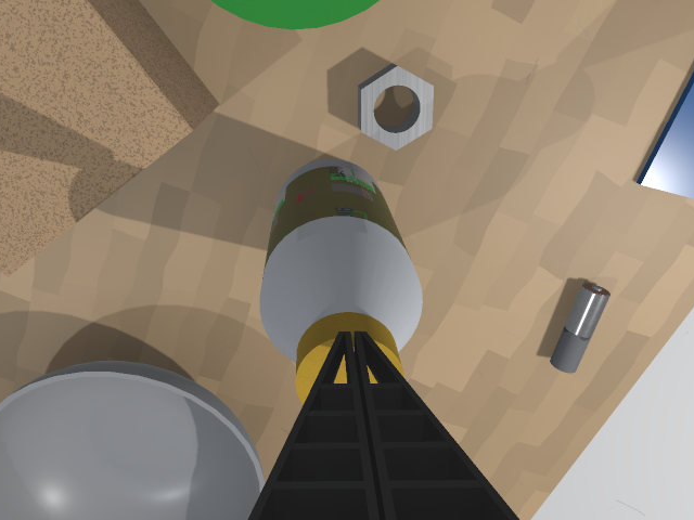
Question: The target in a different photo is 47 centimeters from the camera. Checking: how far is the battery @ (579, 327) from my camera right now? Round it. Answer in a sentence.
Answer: The distance from the camera to the battery @ (579, 327) is 30 centimeters.

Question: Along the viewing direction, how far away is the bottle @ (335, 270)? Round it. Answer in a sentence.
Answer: The bottle @ (335, 270) sits 17 centimeters from the camera.

